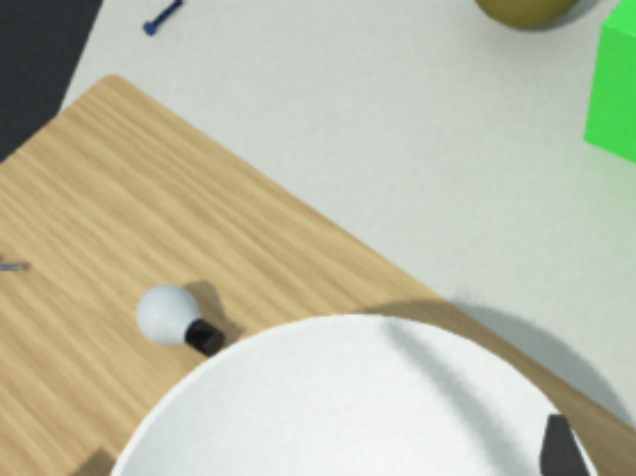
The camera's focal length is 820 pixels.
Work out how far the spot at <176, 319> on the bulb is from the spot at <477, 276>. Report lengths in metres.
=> 0.121 m
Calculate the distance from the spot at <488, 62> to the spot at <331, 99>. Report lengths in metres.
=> 0.074 m
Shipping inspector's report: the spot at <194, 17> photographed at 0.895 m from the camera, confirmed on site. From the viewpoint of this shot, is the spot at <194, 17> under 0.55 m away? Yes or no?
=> no
